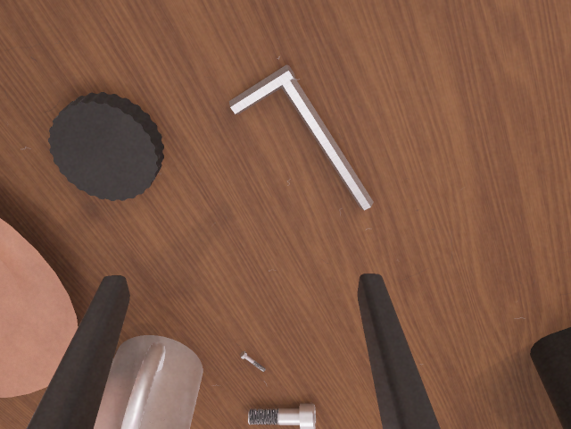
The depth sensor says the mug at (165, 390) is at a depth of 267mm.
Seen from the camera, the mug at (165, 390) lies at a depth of 267mm.
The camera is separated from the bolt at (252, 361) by 297mm.
